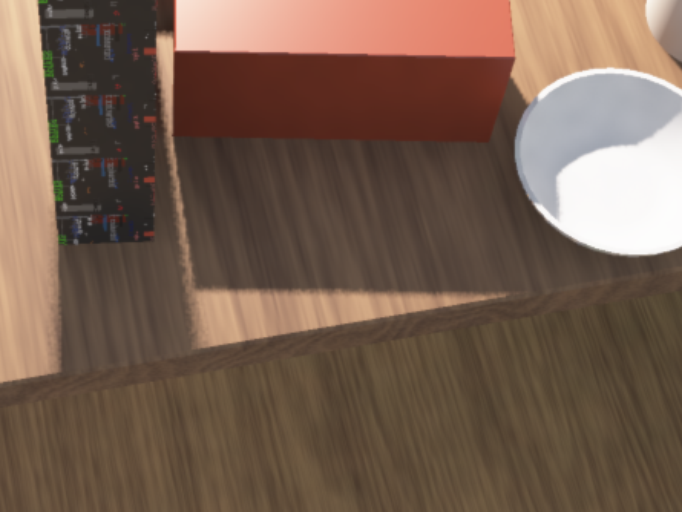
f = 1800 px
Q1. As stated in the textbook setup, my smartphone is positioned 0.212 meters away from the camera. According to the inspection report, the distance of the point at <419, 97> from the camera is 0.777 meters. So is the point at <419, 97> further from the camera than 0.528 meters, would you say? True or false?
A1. true

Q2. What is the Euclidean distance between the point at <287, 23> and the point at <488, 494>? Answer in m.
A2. about 0.635 meters

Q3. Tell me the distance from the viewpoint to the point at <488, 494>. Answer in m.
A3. about 1.313 meters

